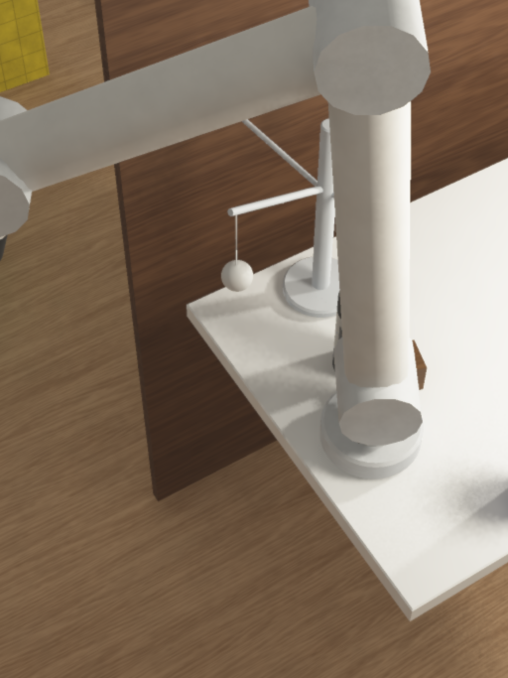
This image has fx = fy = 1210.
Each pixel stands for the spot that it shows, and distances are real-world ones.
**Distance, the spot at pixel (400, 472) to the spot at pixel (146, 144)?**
around 23 inches

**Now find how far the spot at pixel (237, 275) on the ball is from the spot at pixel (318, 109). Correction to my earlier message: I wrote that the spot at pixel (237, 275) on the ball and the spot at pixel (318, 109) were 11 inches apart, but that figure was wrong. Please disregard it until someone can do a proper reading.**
around 16 inches

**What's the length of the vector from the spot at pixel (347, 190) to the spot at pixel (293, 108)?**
around 25 inches

